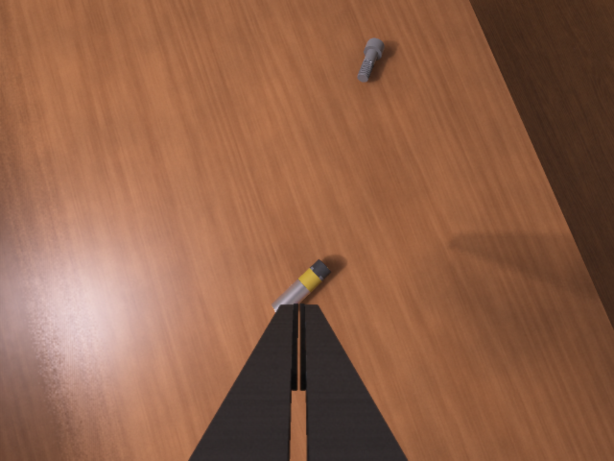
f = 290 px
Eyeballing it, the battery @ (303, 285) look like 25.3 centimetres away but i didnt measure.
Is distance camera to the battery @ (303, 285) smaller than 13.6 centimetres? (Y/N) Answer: N
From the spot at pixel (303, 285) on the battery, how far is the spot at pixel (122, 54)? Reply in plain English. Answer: Roughly 24.6 centimetres.
